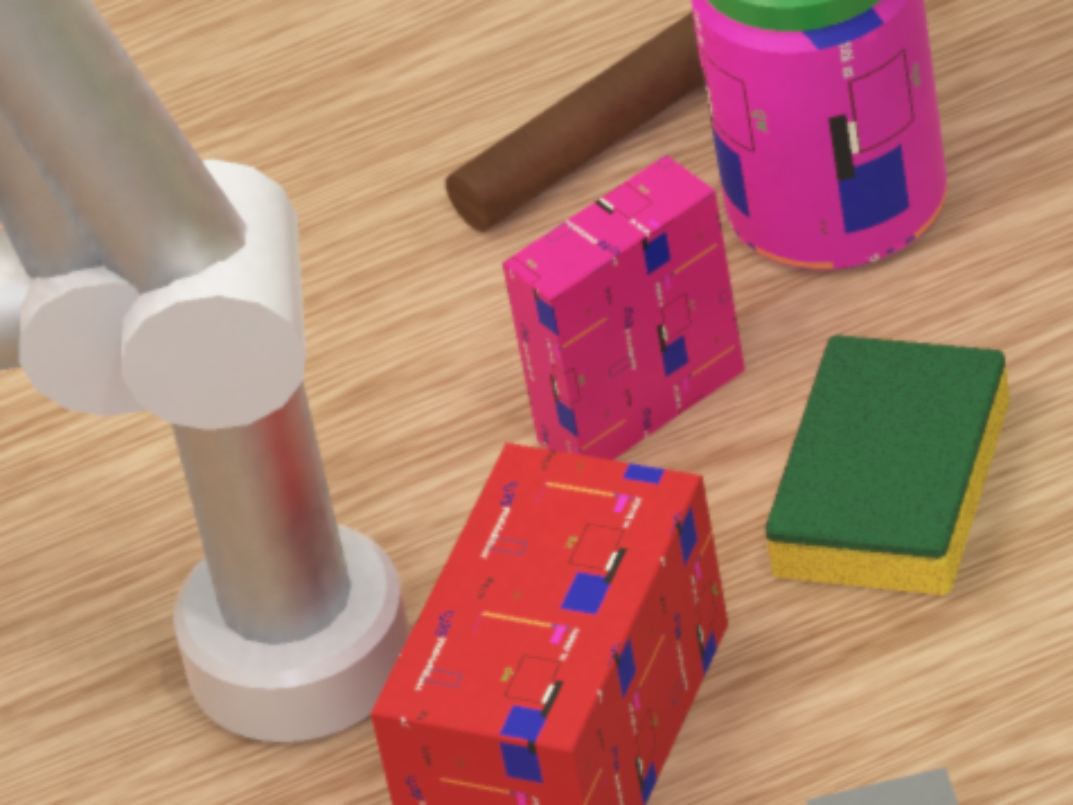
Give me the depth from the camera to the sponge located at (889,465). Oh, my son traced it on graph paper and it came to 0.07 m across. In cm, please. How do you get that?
Actual size ~ 7.0 cm (your figure)
Edge pixels: (795, 434), (981, 491)
Size in the image = sqrt((981 - 795)**2 + (491 - 434)**2) = 195 px
Focal length ~ 6190 px
Distance = focal length * actual size / size in the image = 6190 * 7.0 / 195 = 222.2 cm
